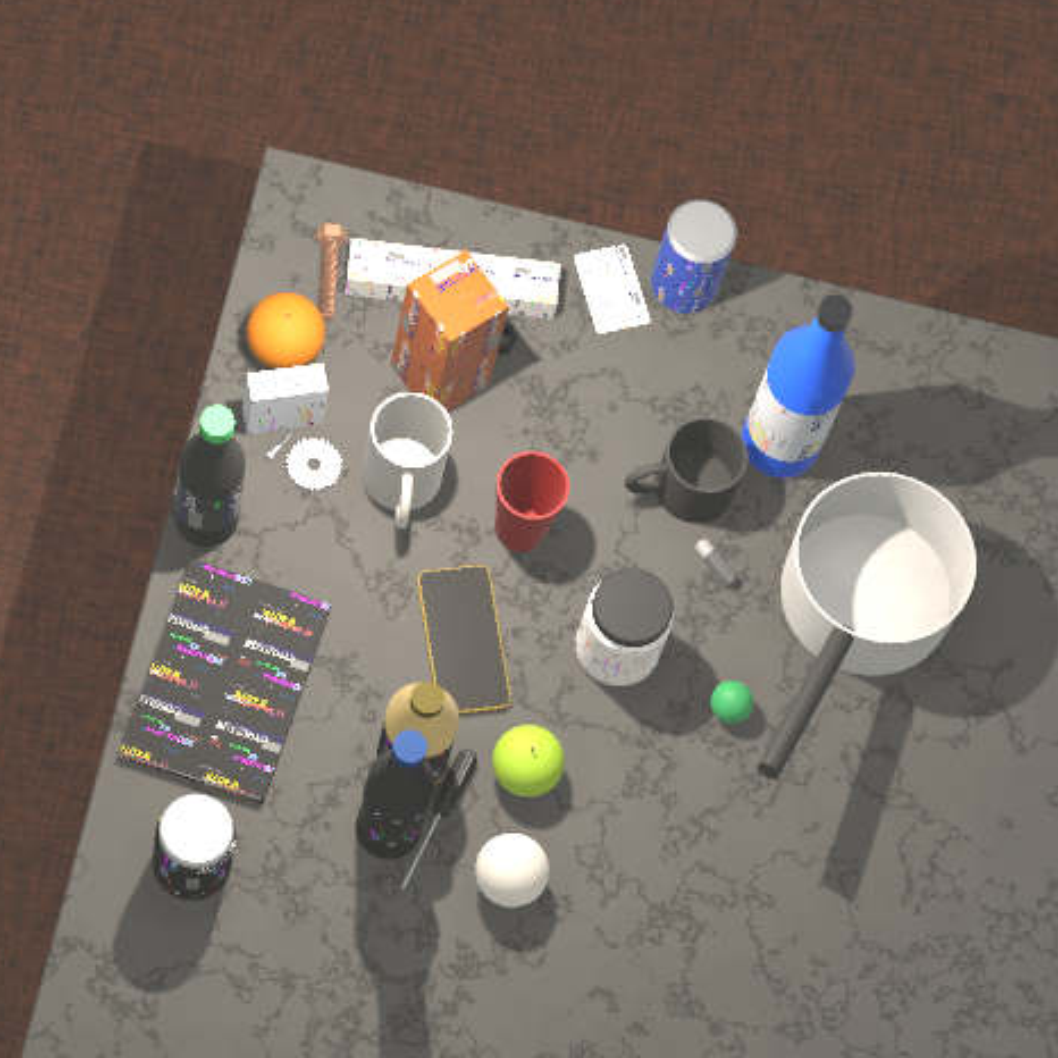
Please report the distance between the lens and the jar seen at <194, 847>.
I'd estimate 12.8 feet.
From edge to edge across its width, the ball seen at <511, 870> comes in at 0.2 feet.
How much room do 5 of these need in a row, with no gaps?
Going by the figure you gave, it's 1 foot.
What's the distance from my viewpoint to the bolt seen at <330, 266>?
Depth: 12.9 feet.
